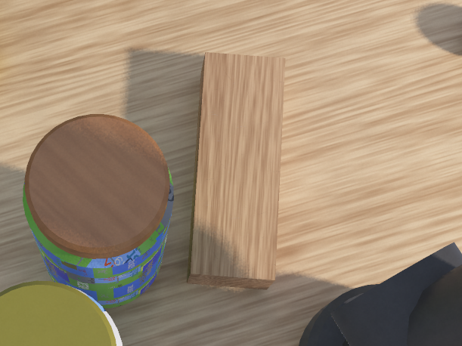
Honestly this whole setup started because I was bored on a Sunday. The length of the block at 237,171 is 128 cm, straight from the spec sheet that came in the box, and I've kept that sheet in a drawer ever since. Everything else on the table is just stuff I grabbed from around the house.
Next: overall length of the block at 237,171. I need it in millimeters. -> I think there's been a mix-up: it looks like 128 mm, not 128 cm.
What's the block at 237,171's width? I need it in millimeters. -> It's about 46 mm across.
